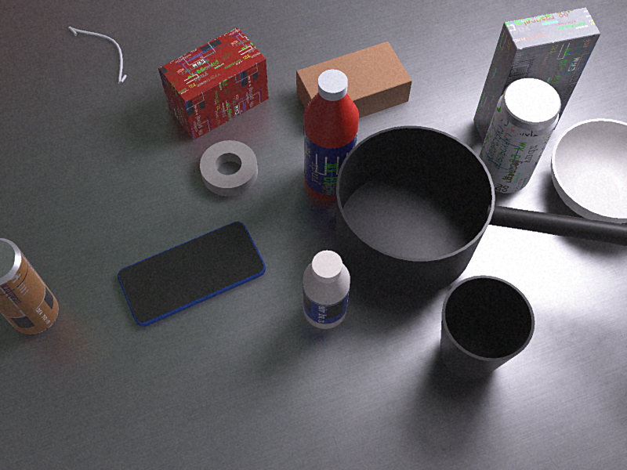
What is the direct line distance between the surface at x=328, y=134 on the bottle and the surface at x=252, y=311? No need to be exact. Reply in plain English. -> Estimated: 0.22 metres.
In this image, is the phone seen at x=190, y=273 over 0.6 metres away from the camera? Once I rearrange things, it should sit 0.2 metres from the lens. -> yes
